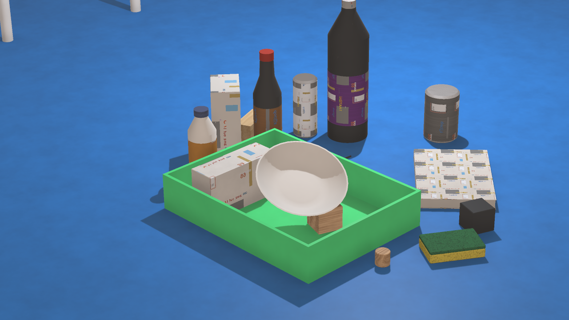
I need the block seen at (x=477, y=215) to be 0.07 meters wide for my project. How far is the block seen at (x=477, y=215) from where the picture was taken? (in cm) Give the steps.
Real span ≈ 6.6 cm
Edges: (459, 214), (494, 216)
Span in pixels = sqrt((494 - 459)^2 + (216 - 214)^2) = 35 px
Focal length ≈ 1310 px
Depth = focal length * real span / span in pixels = 1310 * 6.6 / 35 = 247.0 cm
